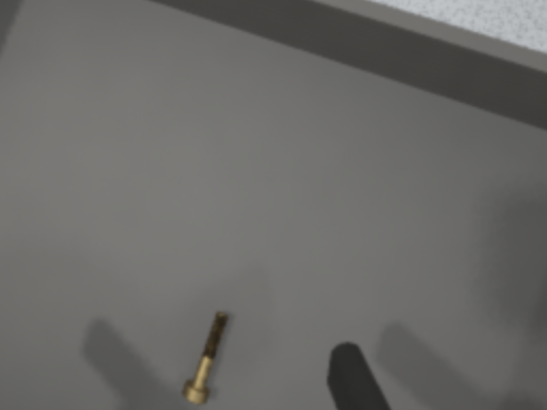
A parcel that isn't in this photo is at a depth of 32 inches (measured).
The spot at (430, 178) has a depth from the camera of 8 inches.
